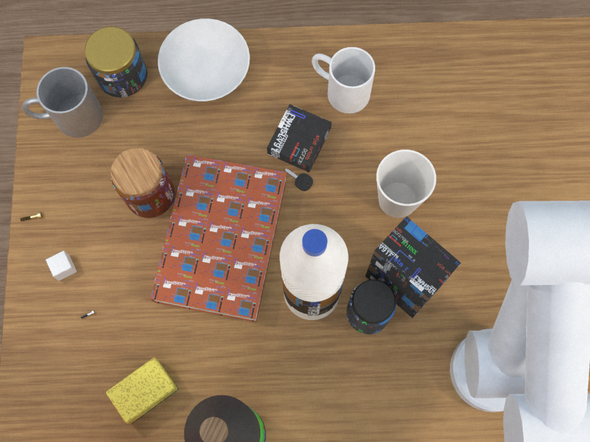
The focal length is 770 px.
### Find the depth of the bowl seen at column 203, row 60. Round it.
About 132 cm.

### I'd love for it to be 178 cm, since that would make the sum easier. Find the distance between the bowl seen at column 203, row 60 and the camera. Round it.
About 132 cm.

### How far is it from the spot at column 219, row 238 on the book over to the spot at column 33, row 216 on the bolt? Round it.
About 31 cm.

